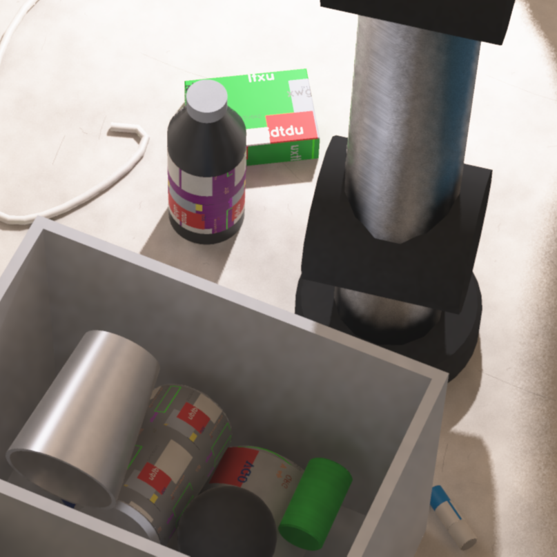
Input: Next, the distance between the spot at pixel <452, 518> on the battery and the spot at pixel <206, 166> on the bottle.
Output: 32 centimetres
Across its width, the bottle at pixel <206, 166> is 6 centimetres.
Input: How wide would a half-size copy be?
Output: 3 centimetres
